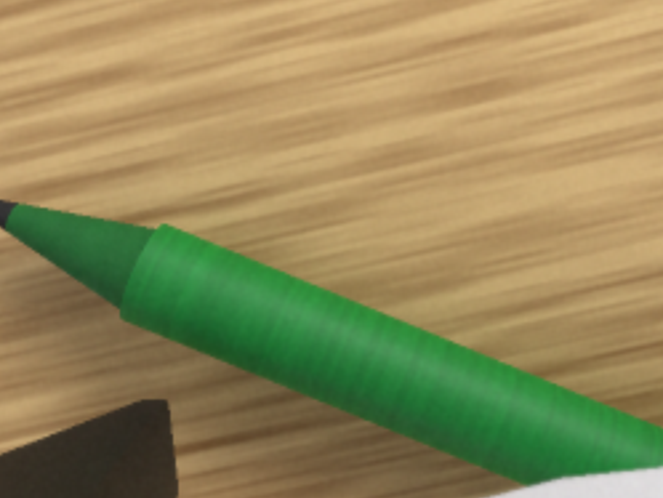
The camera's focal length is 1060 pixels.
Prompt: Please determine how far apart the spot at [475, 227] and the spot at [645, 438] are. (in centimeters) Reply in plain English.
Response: Around 2.8cm.

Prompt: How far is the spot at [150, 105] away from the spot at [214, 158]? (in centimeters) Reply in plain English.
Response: About 0.9cm.

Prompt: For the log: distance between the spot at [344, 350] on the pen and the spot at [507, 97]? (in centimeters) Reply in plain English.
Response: About 3.2cm.

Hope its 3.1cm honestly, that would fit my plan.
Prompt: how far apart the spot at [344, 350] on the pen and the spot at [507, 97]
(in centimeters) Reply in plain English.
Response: It comes to 3.2cm.

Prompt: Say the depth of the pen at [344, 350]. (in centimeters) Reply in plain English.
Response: 10.7cm from the camera.

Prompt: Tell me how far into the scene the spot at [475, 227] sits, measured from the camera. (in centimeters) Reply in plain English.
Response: 11.4cm or so.

